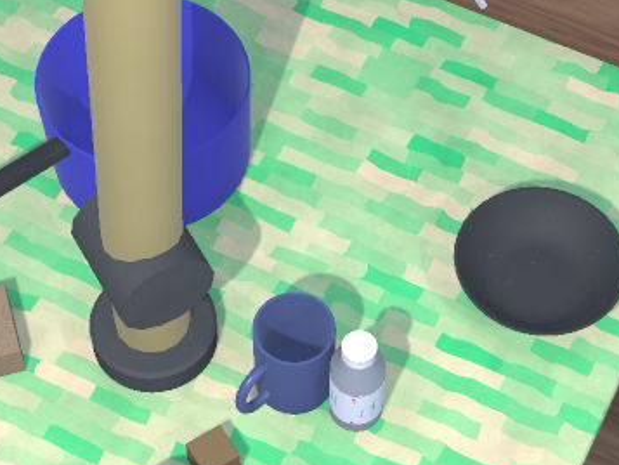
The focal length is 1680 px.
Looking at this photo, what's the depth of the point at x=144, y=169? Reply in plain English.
Somewhere near 1262 mm.
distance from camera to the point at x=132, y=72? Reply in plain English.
Looks like 1167 mm.
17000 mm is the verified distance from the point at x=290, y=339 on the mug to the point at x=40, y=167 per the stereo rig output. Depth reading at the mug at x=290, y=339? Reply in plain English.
1528 mm.
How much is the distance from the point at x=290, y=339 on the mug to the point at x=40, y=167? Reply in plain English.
It looks closer to 272 mm, so I'd double-check that 17000 mm.
